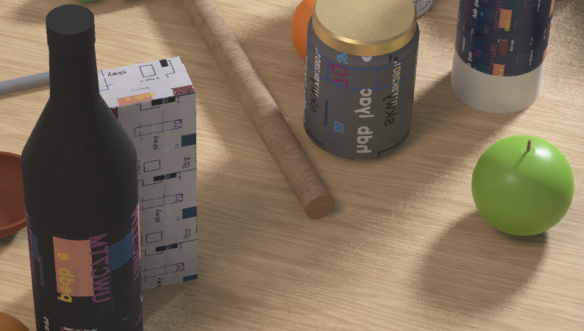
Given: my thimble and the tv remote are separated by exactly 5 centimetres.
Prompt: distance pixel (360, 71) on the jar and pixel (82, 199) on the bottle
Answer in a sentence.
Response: The 3D distance between pixel (360, 71) on the jar and pixel (82, 199) on the bottle comes to 32 centimetres.

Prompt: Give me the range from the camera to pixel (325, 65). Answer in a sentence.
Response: The depth of pixel (325, 65) is 146 centimetres.

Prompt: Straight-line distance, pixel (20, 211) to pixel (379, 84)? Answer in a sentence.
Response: Pixel (20, 211) and pixel (379, 84) are 29 centimetres apart.

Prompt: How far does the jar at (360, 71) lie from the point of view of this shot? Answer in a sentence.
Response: In camera coordinates, the jar at (360, 71) has a depth of 145 centimetres.

